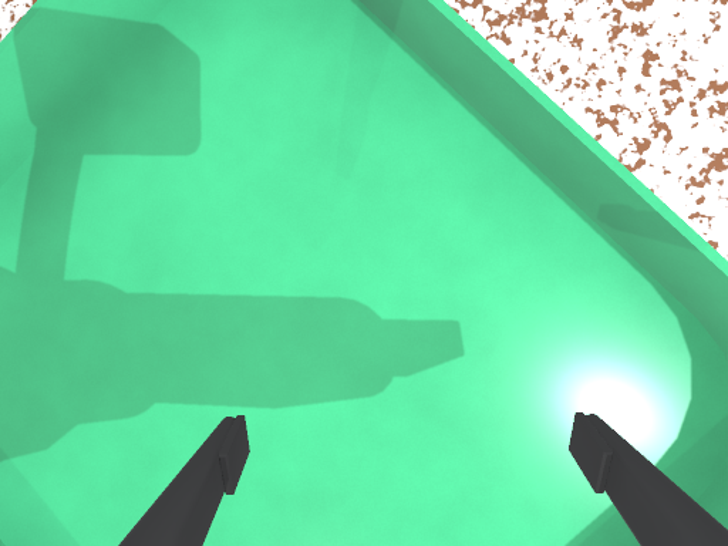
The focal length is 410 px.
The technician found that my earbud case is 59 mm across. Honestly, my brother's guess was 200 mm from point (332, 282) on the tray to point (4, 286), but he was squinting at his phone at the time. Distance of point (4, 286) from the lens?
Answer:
188 mm.
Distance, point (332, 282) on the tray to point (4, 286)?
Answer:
154 mm.
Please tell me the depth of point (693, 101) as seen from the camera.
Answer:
158 mm.
